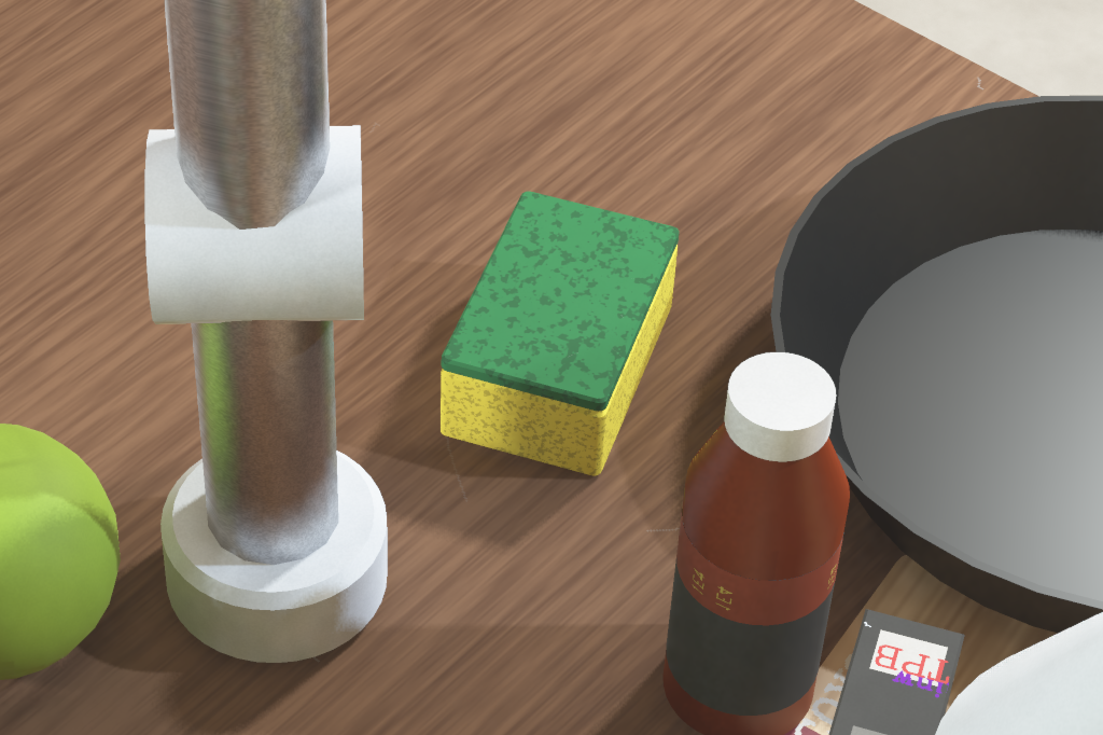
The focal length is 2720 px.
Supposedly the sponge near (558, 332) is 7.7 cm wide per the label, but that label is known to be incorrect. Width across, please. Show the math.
Depth ≈ 92.8 cm
Edge pixels: (472, 294), (645, 367)
Size in pixels = √((645 − 472)² + (367 − 294)²) = 188 px
Physical size = depth × size in pixels / focal length = 92.8 × 188 / 2720 = 6.4 cm
